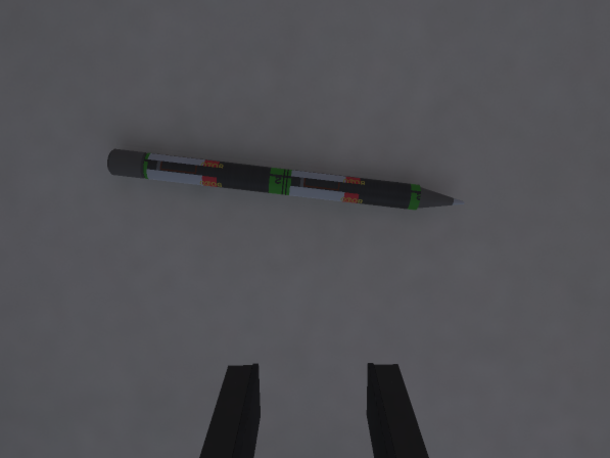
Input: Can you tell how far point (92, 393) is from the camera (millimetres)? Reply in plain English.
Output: Close to 222 mm.
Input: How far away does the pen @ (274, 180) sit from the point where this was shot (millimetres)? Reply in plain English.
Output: 185 mm, roughly.
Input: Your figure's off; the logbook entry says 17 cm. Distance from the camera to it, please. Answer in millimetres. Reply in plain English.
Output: The depth is 170 mm.
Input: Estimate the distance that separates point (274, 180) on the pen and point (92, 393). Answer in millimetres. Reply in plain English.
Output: I get 119 mm.
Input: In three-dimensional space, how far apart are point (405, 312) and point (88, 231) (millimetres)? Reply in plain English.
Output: Straight line: 125 mm.
